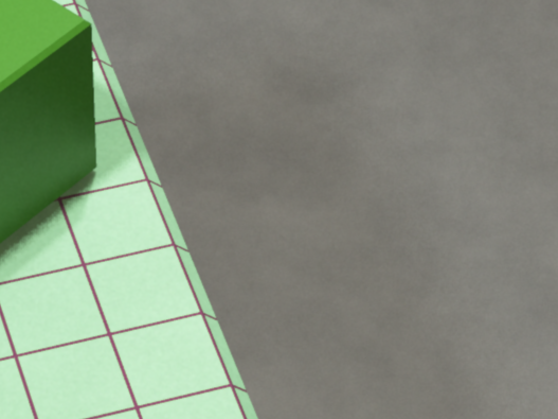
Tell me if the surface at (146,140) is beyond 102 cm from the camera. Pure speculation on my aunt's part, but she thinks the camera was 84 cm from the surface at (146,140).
Yes
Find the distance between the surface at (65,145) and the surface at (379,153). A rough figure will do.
96 cm
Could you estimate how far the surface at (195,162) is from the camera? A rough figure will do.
127 cm or so.
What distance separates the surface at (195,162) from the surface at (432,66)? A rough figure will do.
Straight line: 15 cm.
